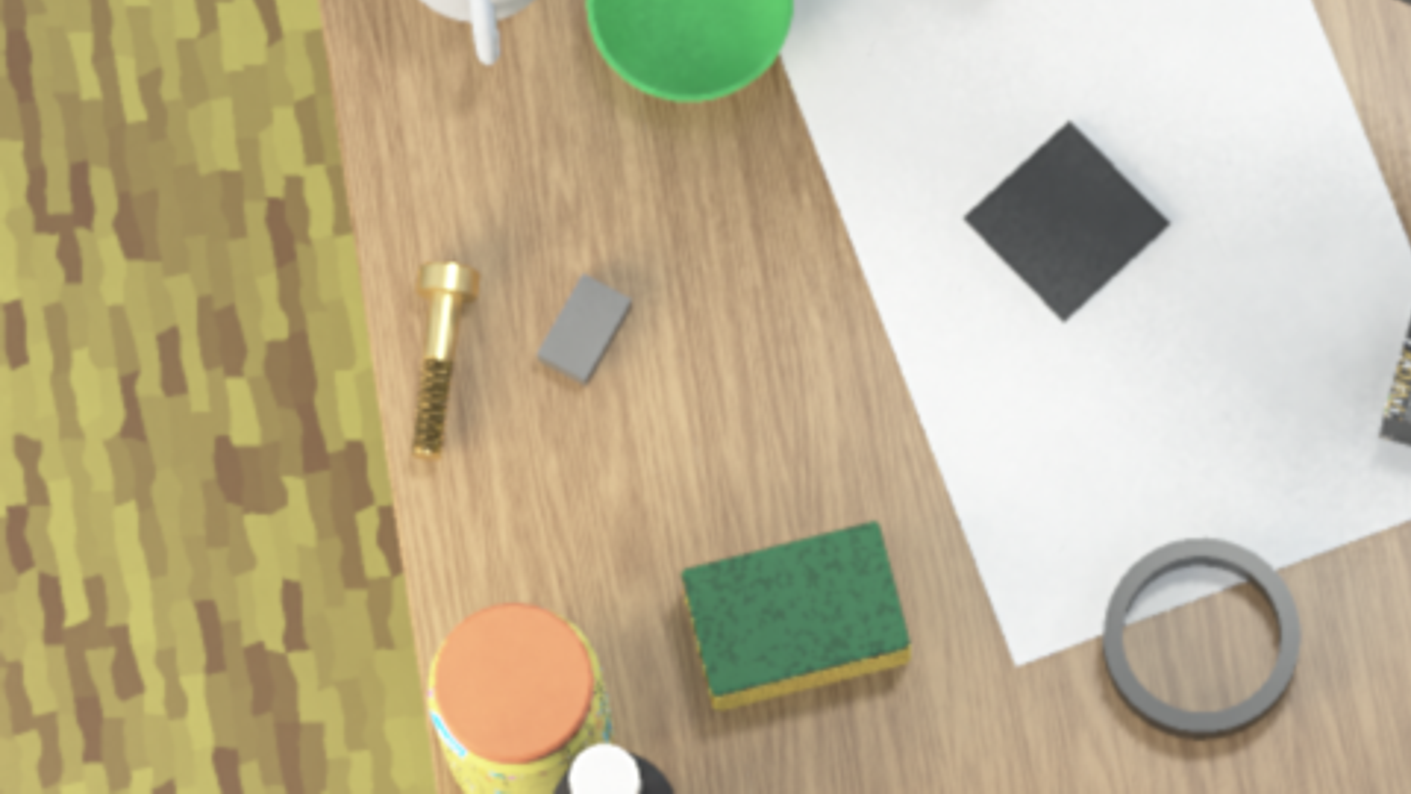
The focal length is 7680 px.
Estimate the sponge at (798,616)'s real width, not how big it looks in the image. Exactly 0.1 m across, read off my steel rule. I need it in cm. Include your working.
Real span = 10.0 cm (given)
No estimate is needed, so the answer is 10.0 cm.
